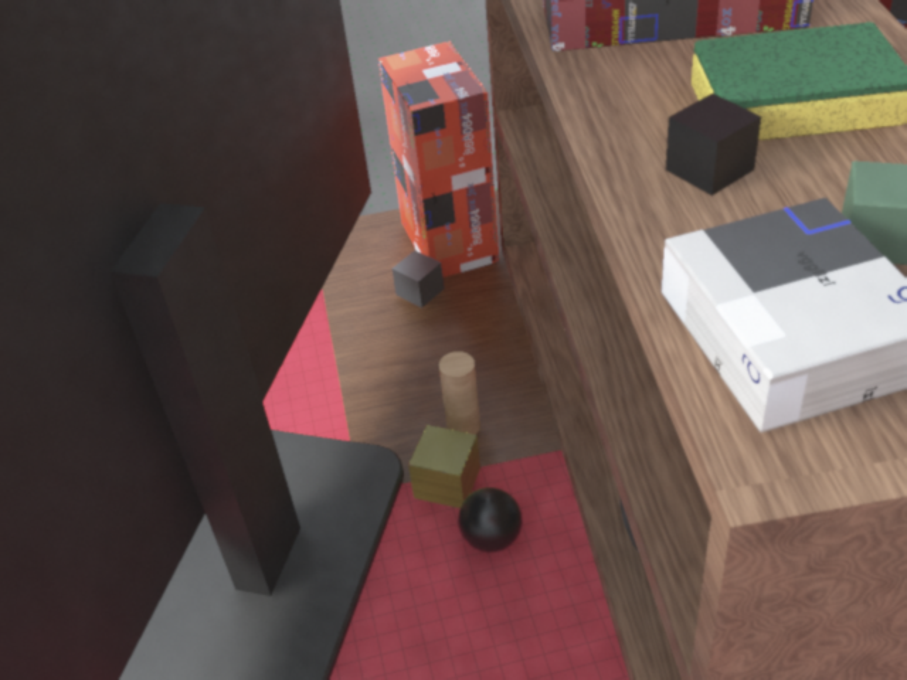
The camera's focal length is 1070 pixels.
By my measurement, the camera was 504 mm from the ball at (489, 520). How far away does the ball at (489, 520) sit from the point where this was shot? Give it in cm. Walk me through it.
Depth = 50.4 cm (given)
No estimate is needed, so the answer is 50.4 cm.
